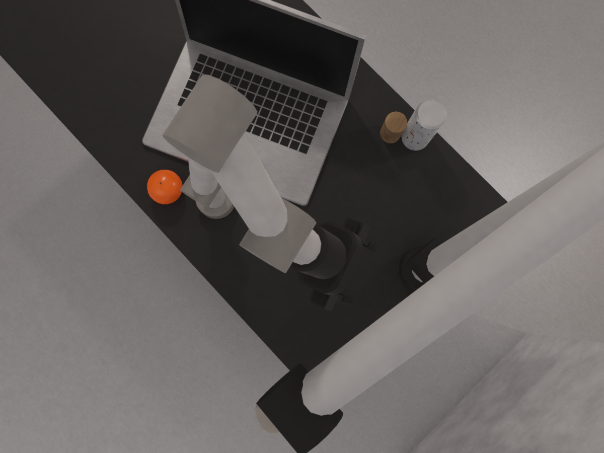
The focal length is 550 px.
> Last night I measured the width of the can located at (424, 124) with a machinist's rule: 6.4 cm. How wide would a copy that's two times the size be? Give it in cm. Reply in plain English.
It works out to 12.8 cm.
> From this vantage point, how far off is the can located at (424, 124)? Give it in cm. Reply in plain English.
116.3 cm from the camera.
